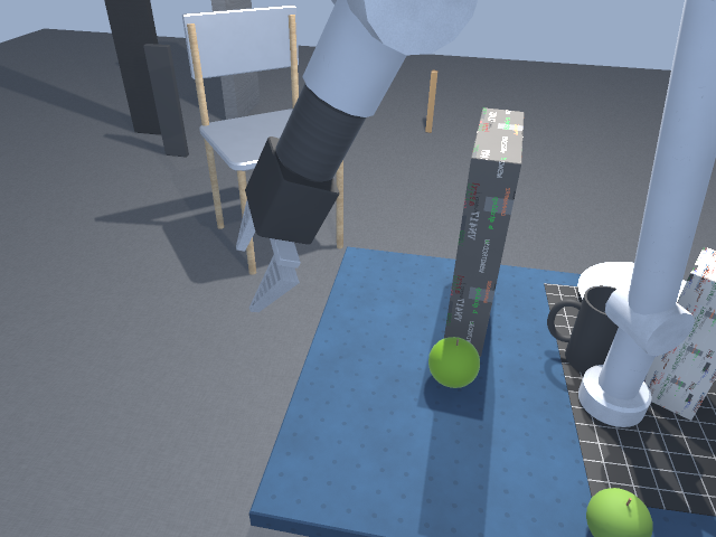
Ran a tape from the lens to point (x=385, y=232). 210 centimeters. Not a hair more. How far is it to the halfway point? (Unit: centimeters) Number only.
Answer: 105
